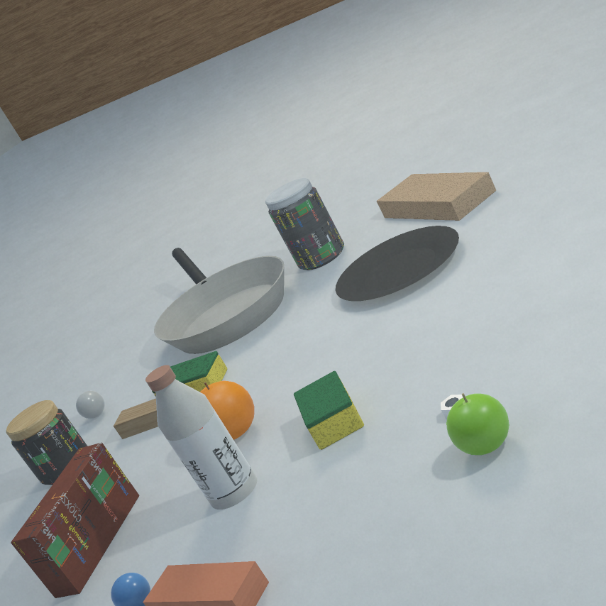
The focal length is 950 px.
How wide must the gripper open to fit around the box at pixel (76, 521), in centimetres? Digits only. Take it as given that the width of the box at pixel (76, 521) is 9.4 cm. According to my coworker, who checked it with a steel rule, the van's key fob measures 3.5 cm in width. 9.4
